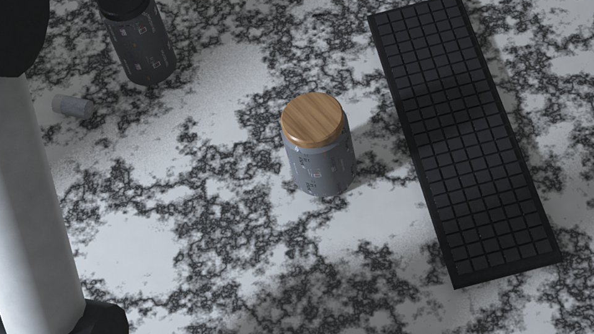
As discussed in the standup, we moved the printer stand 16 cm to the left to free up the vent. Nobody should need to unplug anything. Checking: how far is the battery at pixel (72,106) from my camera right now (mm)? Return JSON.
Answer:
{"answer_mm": 1538}
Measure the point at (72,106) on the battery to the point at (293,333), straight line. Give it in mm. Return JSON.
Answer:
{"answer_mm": 455}
